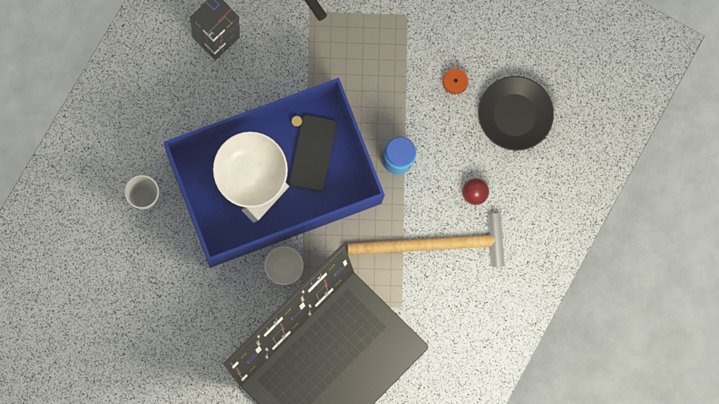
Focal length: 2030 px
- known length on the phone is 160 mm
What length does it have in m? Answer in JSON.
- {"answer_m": 0.16}
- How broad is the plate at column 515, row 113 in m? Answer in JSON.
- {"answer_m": 0.16}
